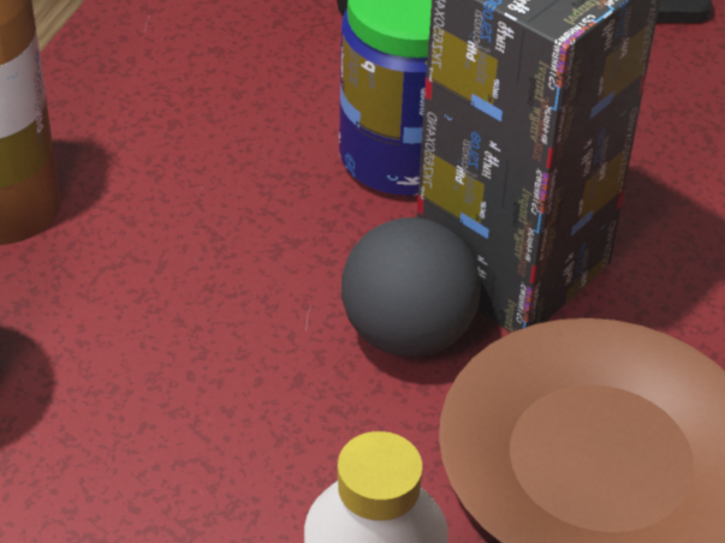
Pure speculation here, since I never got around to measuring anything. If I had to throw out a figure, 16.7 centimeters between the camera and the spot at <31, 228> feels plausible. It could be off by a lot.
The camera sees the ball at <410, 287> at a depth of 75.9 centimeters.
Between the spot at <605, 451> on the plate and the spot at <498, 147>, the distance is 14.9 centimeters.
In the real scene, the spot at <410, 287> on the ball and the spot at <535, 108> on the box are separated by 10.4 centimeters, point to point.
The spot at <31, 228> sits 85.2 centimeters from the camera.
